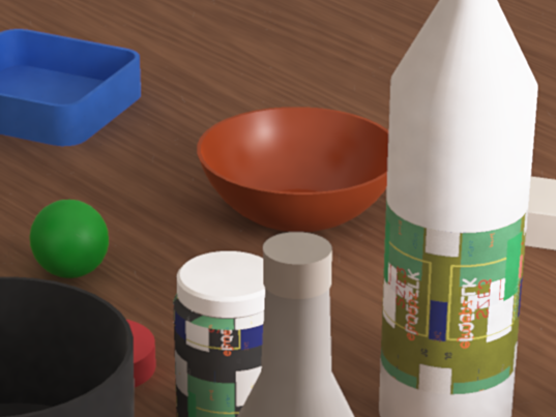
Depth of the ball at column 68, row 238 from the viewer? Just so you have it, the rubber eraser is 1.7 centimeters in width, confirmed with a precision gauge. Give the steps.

Real size ~ 5.5 cm
Edges: (30, 239), (108, 239)
Size in the image = 108 - 30 = 78 px
Focal length ~ 2000 px
Distance = focal length * real size / size in the image = 2000 * 5.5 / 78 = 141.0 cm
